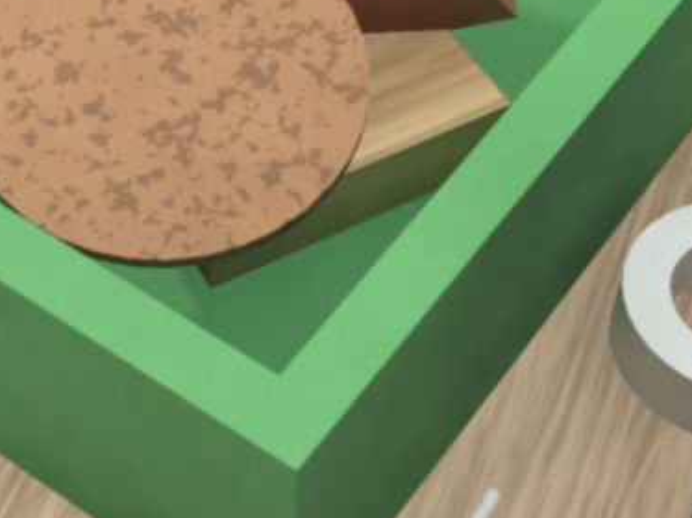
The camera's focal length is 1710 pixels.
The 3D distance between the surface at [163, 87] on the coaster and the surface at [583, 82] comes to 9.1 centimeters.
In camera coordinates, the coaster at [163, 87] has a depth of 36.9 centimeters.
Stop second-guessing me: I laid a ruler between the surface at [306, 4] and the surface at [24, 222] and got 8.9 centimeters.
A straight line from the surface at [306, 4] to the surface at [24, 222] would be 8.9 centimeters long.
